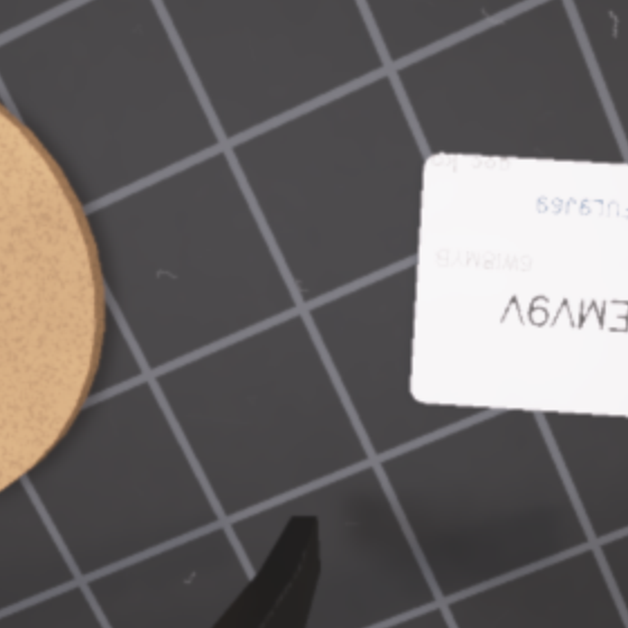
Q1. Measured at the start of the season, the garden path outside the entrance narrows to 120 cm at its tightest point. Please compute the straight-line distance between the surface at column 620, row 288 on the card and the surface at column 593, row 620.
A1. 7.9 cm

